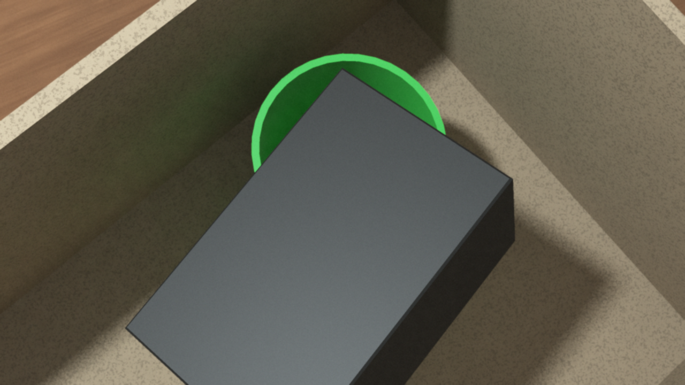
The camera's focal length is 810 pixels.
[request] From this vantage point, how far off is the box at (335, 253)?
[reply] 24.4 centimetres
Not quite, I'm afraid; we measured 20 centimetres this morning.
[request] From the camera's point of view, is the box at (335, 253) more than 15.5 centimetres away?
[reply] yes
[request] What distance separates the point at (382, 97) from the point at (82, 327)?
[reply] 18.6 centimetres
